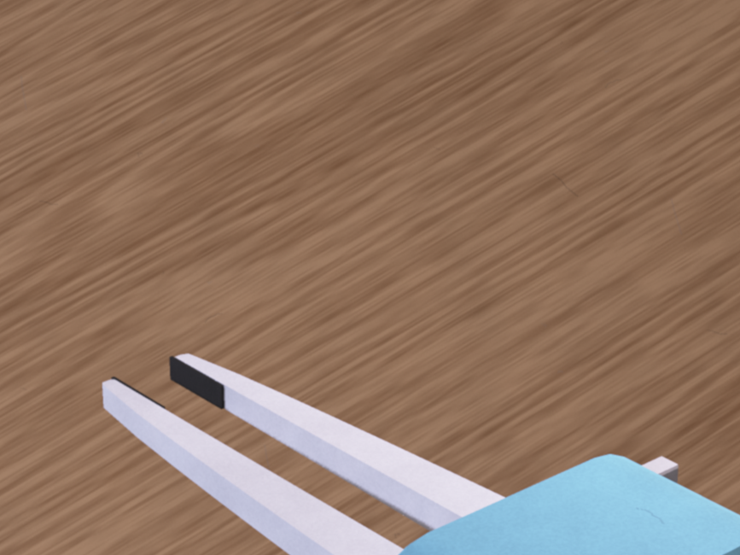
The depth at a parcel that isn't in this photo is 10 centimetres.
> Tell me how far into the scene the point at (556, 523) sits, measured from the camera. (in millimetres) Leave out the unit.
453
